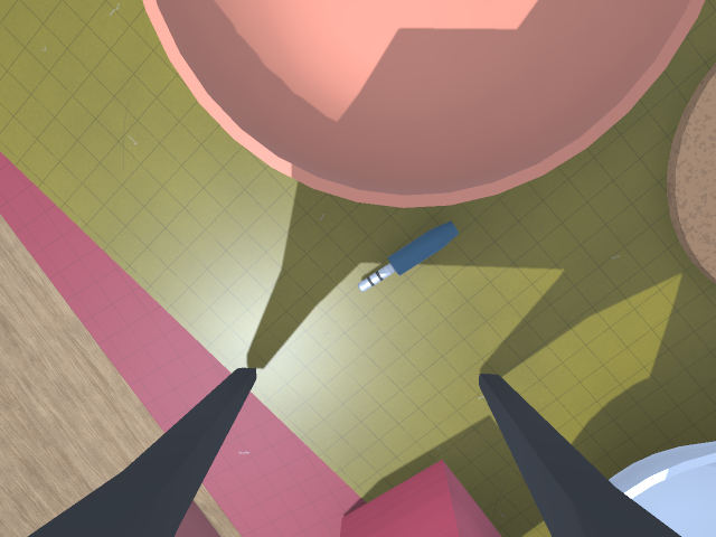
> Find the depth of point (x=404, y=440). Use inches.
6.2
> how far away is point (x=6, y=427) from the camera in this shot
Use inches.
49.3
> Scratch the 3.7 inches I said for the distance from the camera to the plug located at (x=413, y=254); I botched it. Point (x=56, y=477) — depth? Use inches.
50.4
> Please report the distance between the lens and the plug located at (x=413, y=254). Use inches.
5.3
